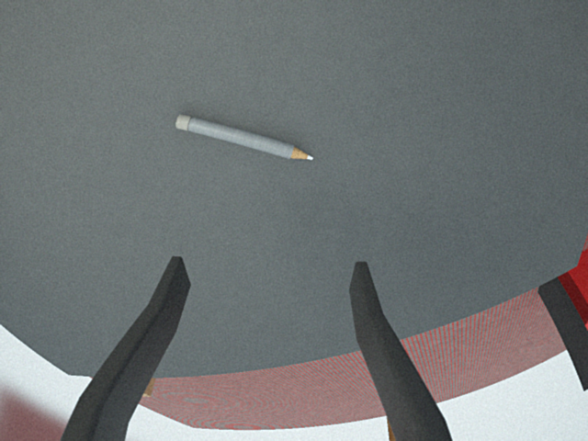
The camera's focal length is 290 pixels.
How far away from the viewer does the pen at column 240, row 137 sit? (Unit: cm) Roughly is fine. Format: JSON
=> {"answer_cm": 19}
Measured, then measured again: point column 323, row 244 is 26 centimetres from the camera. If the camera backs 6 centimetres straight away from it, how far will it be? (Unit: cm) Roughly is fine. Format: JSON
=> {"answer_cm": 32}
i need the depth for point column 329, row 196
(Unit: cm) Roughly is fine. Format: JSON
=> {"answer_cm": 23}
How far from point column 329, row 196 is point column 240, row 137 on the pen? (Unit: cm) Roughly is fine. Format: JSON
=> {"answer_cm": 8}
